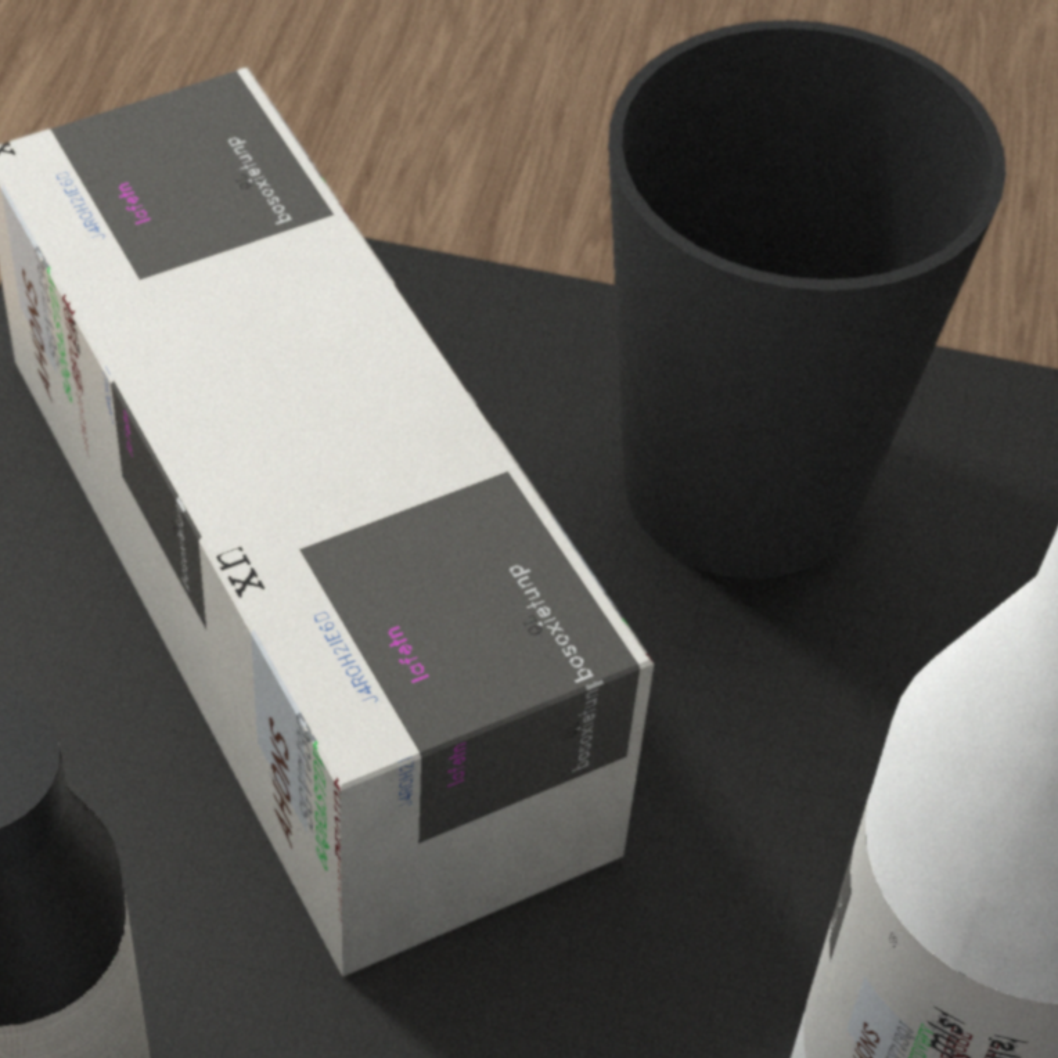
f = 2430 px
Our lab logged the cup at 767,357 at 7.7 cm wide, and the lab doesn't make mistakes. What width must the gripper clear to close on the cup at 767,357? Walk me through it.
True size ≈ 7.7 cm (your figure)
No estimate is needed, so the answer is 7.7 cm.
